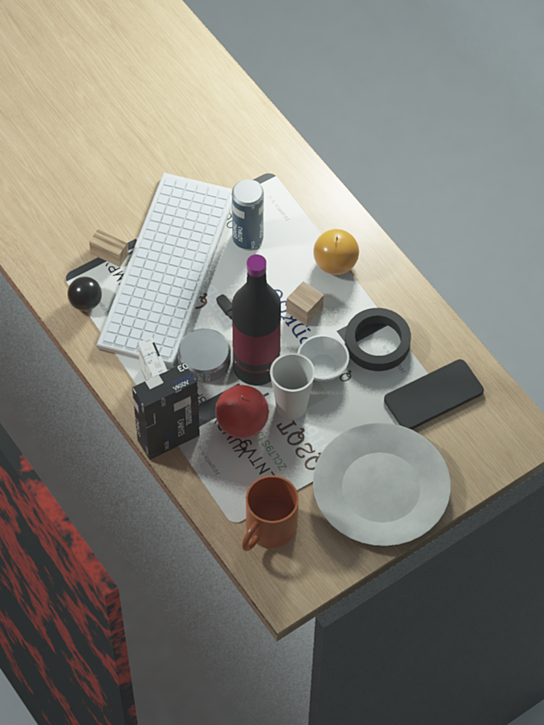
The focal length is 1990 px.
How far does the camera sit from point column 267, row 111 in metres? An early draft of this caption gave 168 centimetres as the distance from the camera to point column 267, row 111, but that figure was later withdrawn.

3.48 metres

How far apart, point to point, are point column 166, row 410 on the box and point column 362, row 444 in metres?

0.32 metres

